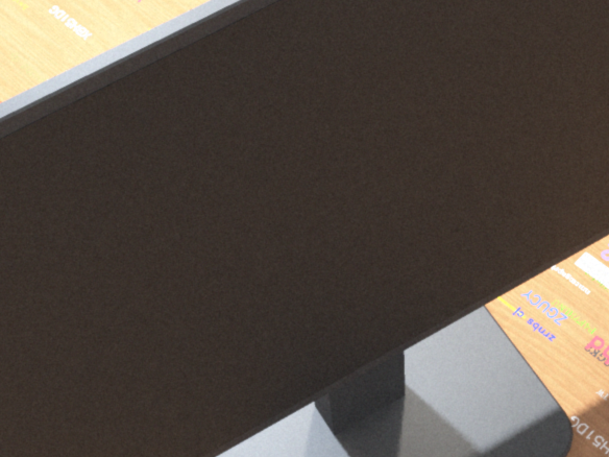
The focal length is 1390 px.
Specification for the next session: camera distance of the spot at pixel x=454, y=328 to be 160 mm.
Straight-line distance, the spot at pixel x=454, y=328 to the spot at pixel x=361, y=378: 109 mm.
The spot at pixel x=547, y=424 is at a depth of 901 mm.
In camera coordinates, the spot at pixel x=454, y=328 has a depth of 942 mm.
